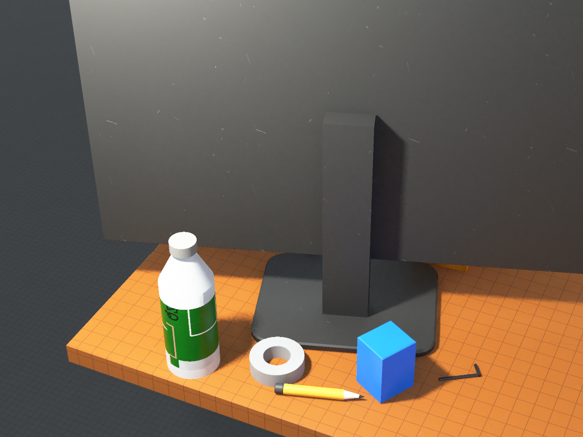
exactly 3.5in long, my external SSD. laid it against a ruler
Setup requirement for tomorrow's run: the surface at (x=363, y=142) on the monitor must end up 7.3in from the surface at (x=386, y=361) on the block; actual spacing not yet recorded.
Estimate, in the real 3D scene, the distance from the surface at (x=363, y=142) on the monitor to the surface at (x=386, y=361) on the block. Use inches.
9.4in
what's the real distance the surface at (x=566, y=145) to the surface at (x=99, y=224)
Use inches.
66.5in
